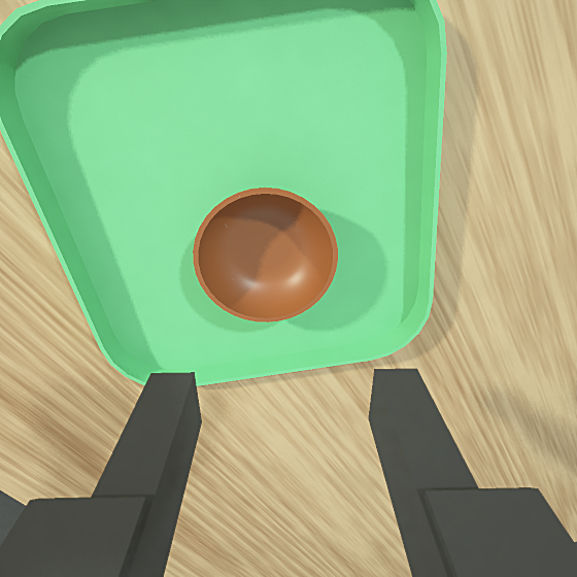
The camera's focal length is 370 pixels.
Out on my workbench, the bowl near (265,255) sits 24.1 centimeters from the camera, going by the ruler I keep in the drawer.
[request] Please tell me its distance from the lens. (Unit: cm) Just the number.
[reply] 24.1
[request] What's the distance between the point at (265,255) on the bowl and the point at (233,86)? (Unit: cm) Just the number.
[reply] 9.8
